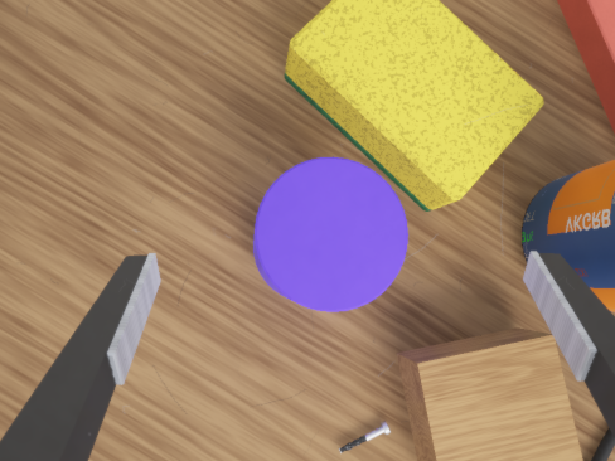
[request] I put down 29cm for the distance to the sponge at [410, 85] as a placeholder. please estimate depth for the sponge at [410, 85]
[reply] The sponge at [410, 85] sits about 21.7cm away.
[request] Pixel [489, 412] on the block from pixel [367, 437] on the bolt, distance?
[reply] The distance is about 5.4cm.
